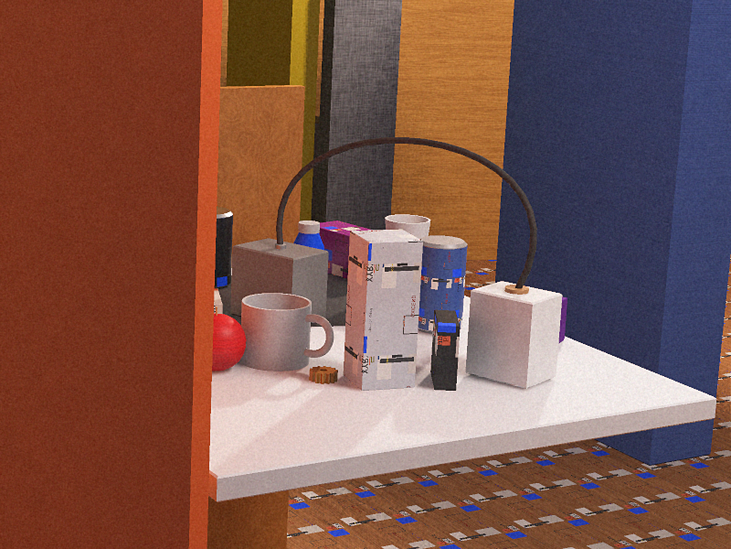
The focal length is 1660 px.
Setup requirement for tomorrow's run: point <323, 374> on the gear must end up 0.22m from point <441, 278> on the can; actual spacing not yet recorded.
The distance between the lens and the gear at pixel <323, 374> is 1.97m.
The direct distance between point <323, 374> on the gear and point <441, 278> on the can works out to 0.29m.
